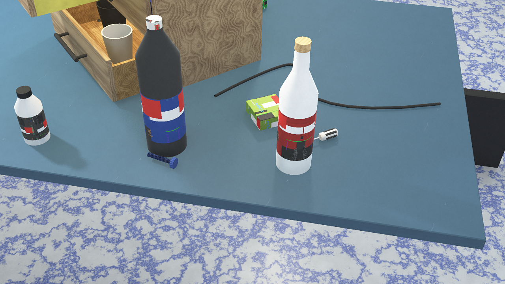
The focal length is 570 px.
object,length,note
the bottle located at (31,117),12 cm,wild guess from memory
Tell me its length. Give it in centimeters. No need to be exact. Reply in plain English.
The longest visible dimension of the bottle located at (31,117) is 14 cm.
